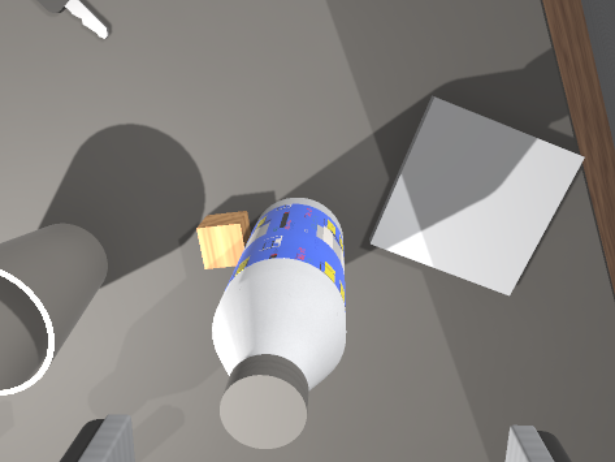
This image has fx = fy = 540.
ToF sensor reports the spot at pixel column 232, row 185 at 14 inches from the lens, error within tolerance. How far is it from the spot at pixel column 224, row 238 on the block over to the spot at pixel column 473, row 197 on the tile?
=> Straight line: 6 inches.
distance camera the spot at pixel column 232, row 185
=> It's 14 inches away.
